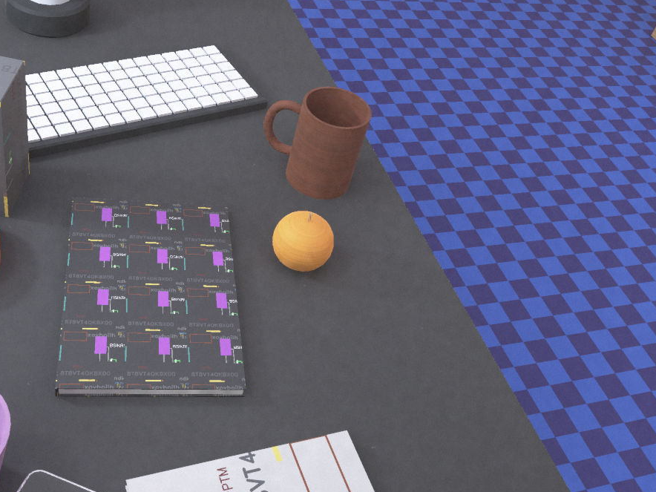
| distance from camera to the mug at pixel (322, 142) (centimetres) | 84 |
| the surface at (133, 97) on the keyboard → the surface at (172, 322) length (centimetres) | 32 |
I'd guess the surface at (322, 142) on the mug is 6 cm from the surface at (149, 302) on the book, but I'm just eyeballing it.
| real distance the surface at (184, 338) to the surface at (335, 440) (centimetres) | 16 |
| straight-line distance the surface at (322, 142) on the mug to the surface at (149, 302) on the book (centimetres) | 25 |
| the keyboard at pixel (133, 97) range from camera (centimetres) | 91 |
